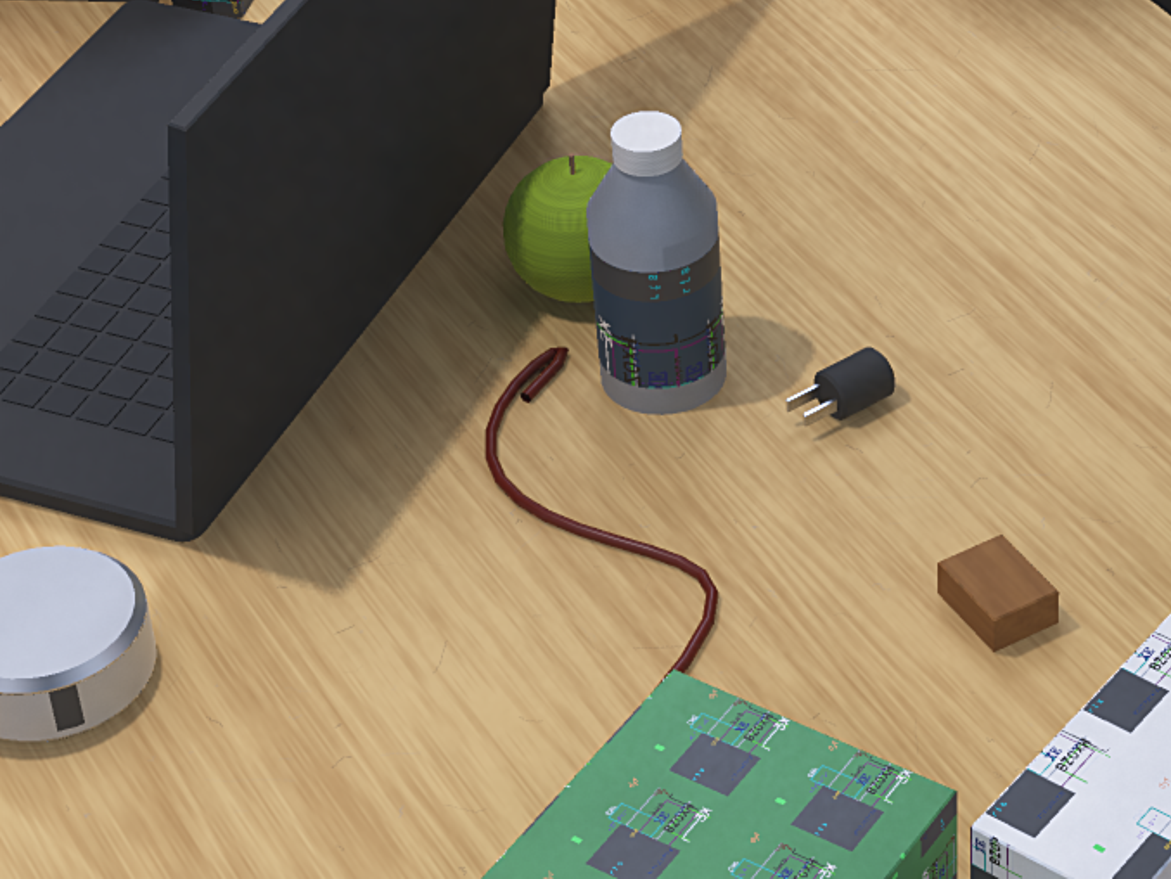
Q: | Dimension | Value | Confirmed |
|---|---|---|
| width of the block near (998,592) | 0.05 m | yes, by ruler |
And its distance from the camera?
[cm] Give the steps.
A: Physical size ≈ 5.0 cm (from the question)
Edges: (961, 553), (1036, 632)
Size in the image = √((1036 - 961)² + (632 - 553)²) = 109 px
Focal length ≈ 3340 px
Distance = focal length · physical size / size in the image = 3340 · 5.0 / 109 = 153.2 cm
